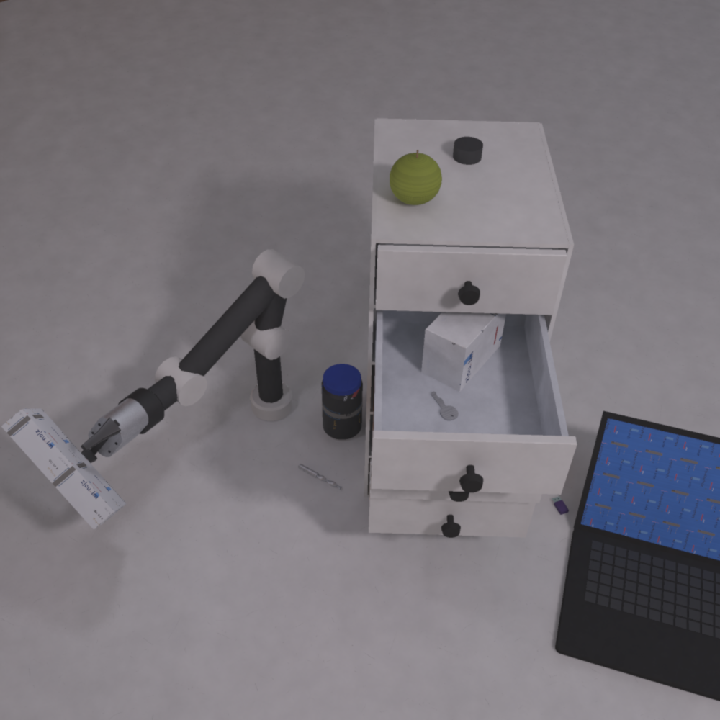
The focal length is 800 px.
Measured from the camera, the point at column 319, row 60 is 2540 millimeters away.
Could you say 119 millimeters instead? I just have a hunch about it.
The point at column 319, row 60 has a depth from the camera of 2540 millimeters.
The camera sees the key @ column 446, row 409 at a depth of 1065 millimeters.
